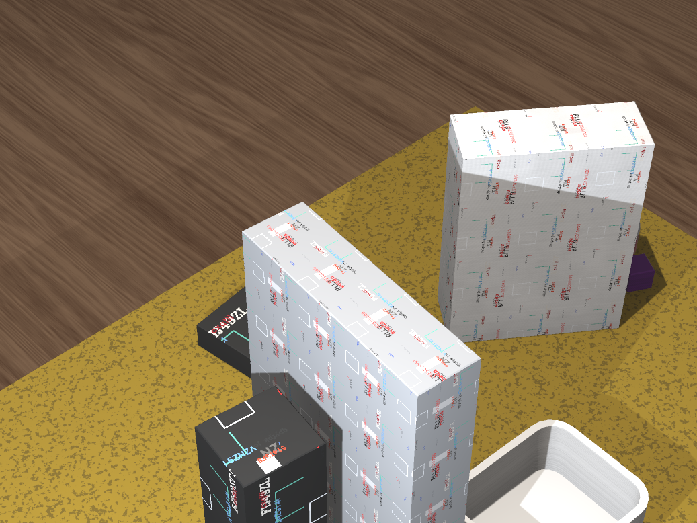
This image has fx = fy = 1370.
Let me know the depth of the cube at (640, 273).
52 inches
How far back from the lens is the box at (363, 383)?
36.7 inches
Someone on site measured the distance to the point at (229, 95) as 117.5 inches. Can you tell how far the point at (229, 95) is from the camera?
117.5 inches
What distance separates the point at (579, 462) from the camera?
44.9 inches
